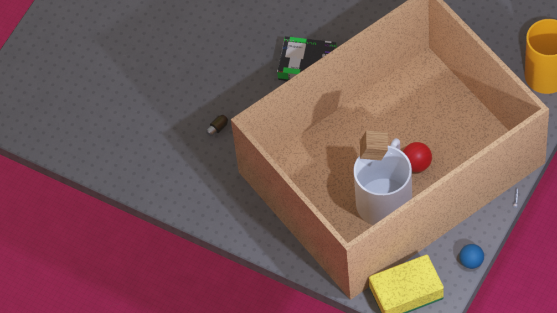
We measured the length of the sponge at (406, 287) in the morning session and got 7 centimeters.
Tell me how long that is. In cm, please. 7 centimeters.
